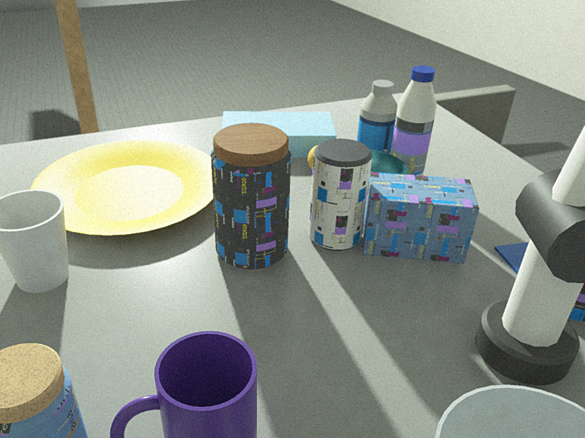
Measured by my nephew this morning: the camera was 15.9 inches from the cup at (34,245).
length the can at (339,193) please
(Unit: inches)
3.8 inches.
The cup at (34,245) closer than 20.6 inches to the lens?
Yes.
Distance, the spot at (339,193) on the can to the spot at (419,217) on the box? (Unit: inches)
2.7 inches.
